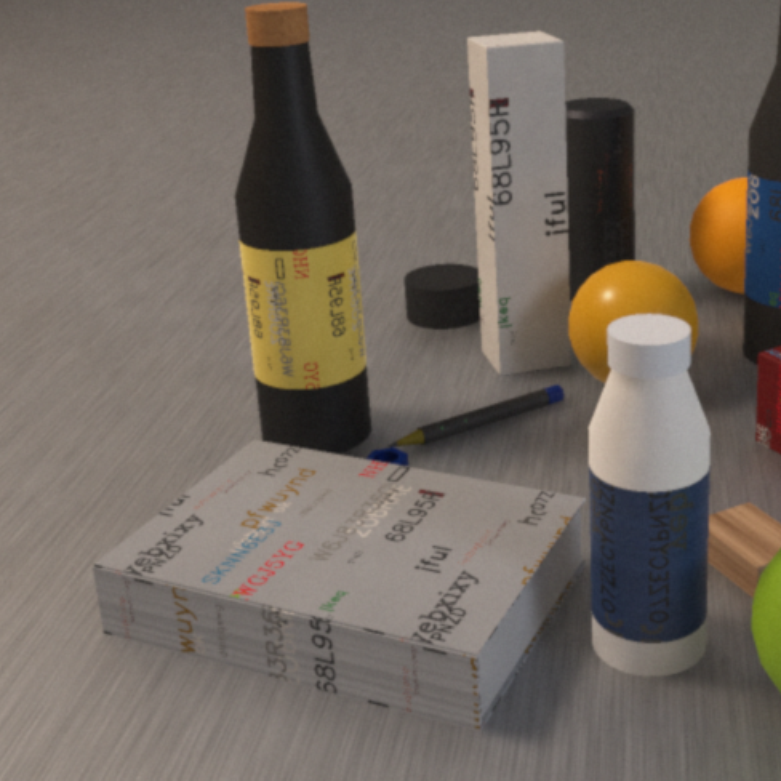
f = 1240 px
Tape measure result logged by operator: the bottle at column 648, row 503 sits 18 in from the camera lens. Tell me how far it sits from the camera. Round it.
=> 18 in
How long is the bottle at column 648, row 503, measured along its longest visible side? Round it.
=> 6 in
